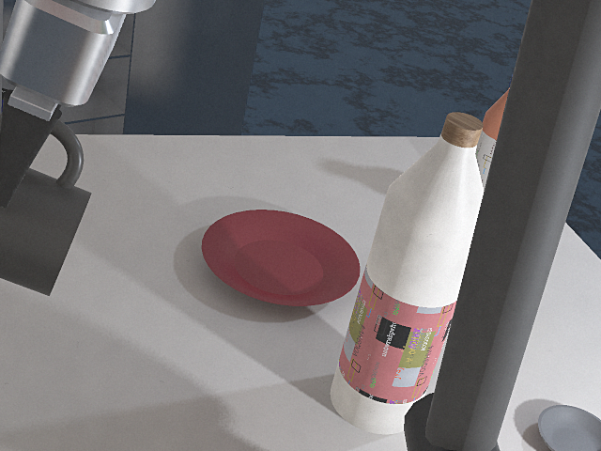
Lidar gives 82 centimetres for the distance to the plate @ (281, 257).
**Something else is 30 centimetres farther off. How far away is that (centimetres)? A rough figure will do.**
112

